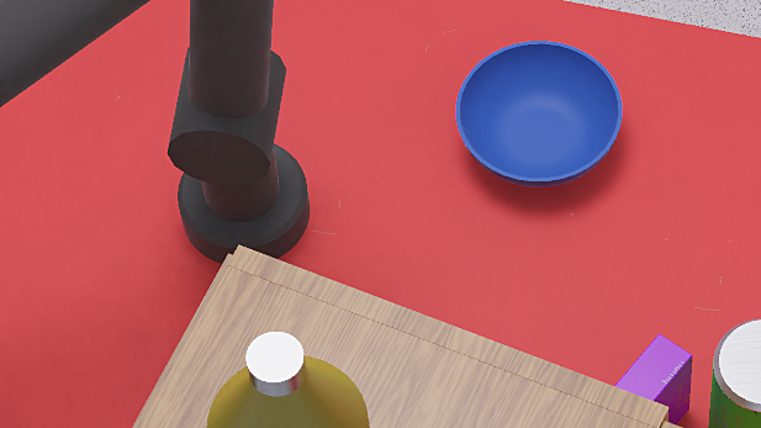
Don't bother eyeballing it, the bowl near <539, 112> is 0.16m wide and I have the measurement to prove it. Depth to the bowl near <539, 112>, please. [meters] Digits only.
3.09
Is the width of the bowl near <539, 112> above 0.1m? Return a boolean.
True
